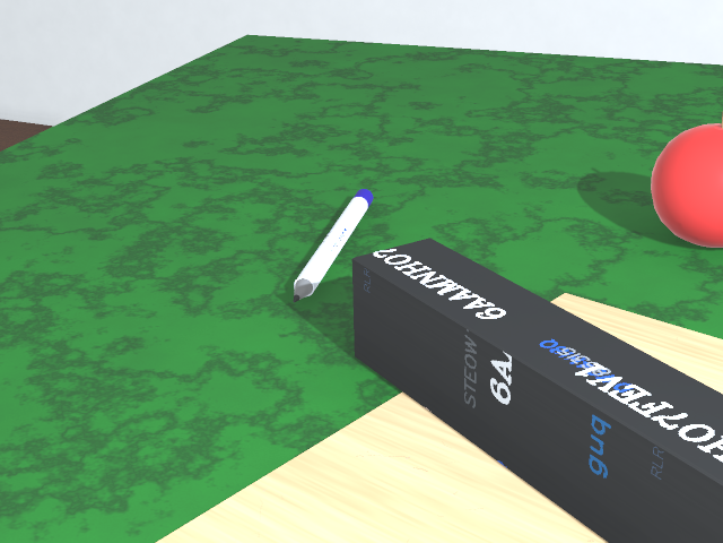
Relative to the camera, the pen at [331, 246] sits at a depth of 61.2 cm.
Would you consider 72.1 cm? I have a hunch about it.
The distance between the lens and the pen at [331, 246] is 61.2 cm.
